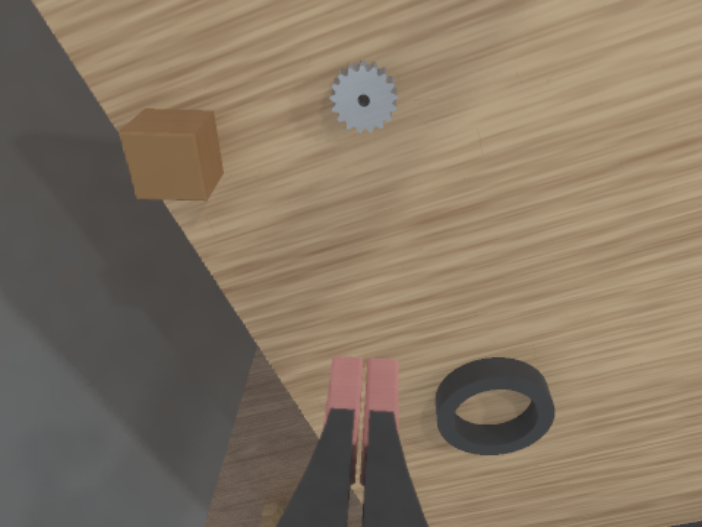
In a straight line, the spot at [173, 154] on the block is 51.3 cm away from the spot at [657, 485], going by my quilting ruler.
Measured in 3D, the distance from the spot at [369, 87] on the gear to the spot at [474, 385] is 23.2 cm.
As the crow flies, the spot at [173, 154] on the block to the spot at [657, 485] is 51.3 cm.
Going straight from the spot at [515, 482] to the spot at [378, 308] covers 24.9 cm.
